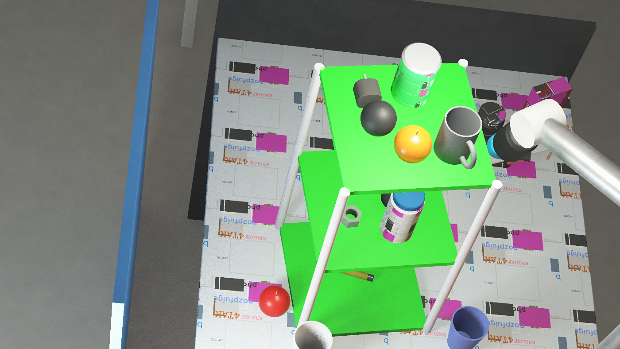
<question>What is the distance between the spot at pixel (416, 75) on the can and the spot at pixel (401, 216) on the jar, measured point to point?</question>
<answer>1 foot.</answer>
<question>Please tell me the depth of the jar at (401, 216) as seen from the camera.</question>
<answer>8.4 feet.</answer>
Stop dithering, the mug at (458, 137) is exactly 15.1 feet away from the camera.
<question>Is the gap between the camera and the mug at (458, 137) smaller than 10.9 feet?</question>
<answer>No.</answer>
